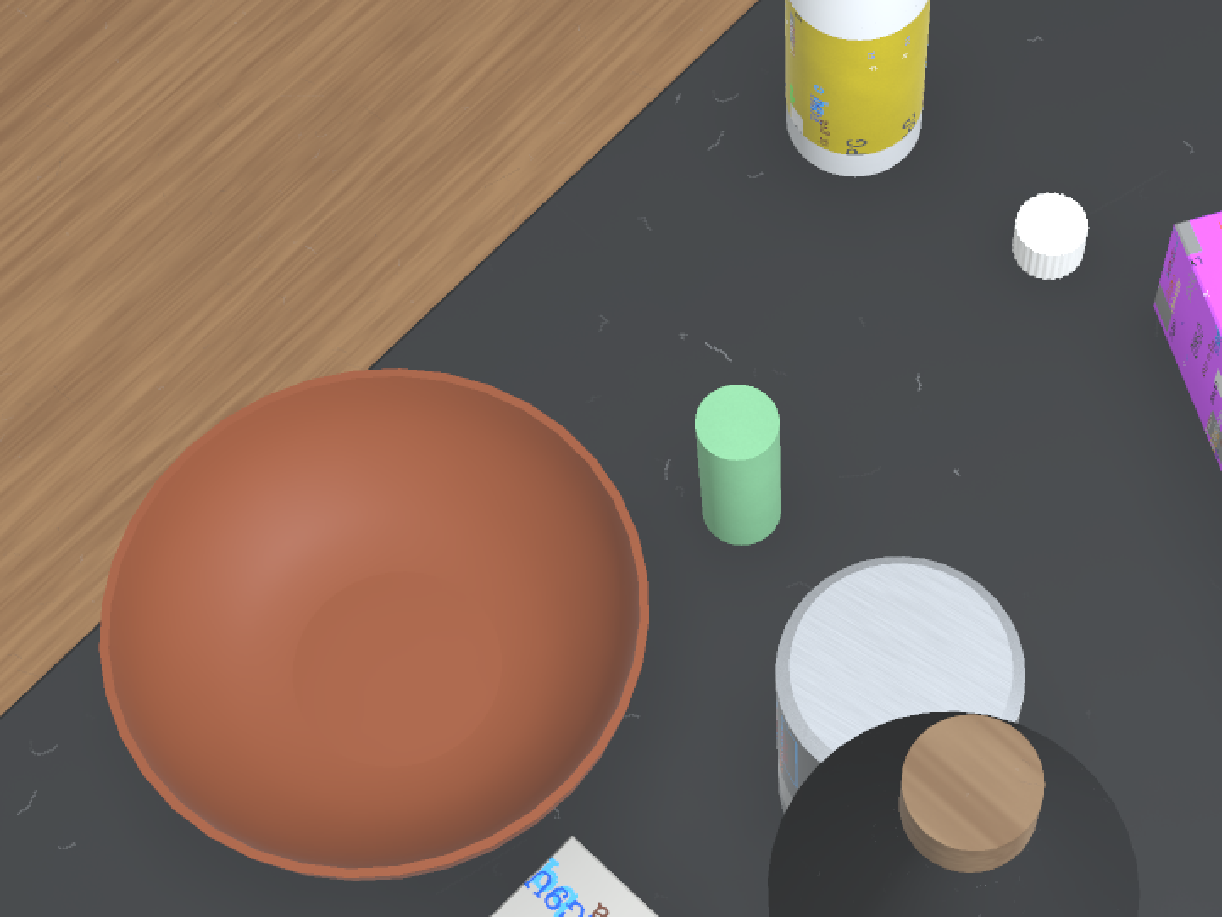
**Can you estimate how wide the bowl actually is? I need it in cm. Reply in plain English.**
Around 17.3 centimeters, I'd say.

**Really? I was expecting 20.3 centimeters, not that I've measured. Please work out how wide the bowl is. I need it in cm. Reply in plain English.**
The bowl: about 17.3 centimeters.

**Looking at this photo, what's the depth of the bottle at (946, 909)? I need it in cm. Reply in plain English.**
Roughly 57.6 centimeters.

